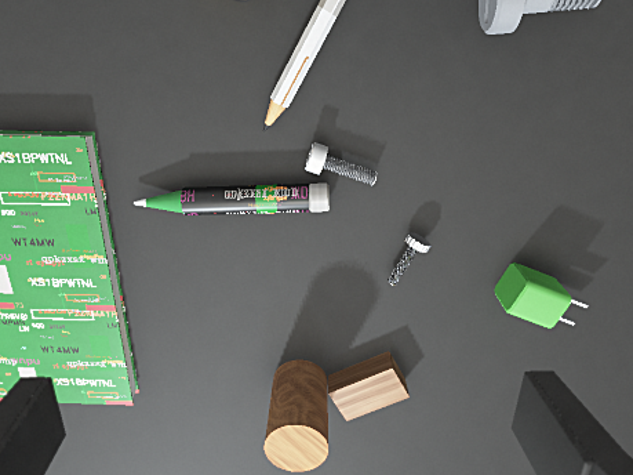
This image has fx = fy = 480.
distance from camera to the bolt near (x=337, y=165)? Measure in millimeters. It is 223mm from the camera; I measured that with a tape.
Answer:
223
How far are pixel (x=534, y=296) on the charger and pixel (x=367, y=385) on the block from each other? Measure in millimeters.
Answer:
100
